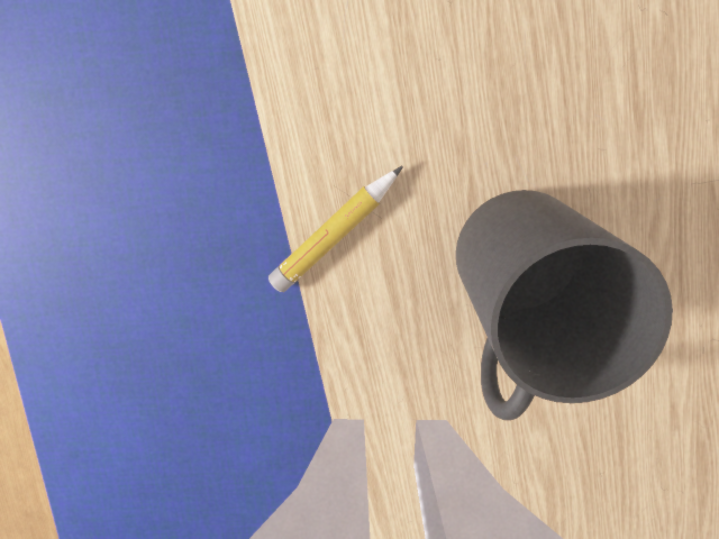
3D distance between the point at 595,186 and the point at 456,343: 5.2 inches
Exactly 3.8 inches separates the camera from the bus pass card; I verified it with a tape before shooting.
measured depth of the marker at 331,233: 13.9 inches
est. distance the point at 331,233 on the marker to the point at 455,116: 4 inches
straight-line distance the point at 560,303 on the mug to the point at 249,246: 7.8 inches
